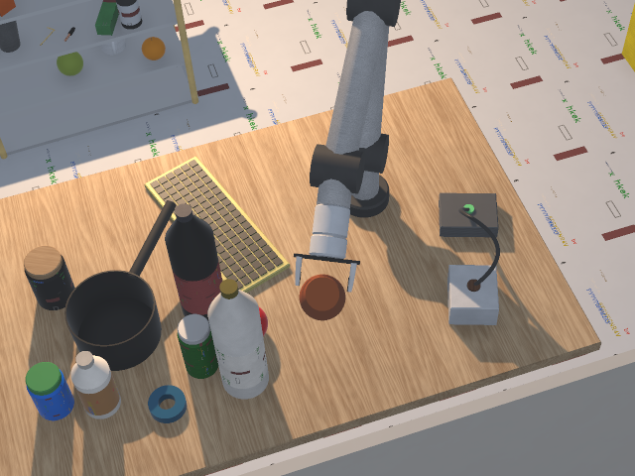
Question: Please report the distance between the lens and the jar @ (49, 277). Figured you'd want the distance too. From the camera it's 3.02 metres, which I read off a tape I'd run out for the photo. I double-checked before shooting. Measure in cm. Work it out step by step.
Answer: Depth ≈ 302.0 cm (given)
There's nothing to calculate: the depth is 302.0 cm.
